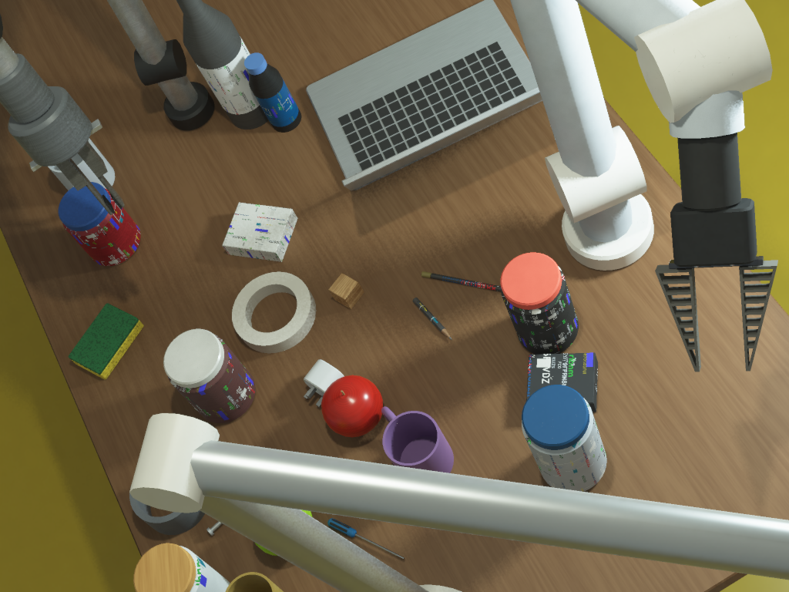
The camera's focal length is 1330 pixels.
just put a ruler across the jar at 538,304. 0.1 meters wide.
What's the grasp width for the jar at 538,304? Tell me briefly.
0.1 meters wide.
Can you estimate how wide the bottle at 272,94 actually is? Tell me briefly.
0.06 meters
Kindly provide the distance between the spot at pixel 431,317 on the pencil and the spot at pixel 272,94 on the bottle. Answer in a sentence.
It comes to 0.55 meters.
